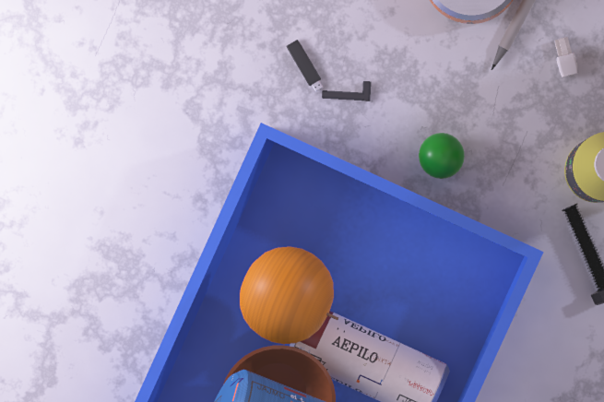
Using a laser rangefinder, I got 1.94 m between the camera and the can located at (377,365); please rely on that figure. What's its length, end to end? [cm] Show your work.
Depth ≈ 194.0 cm (your figure)
Opposite edges: (311, 336), (439, 394)
Size in the image = sqrt((439 - 311)^2 + (394 - 336)^2) = 141 px
Focal length ≈ 1820 px
Actual size = depth * size in the image / focal length = 194.0 * 141 / 1820 = 15.0 cm
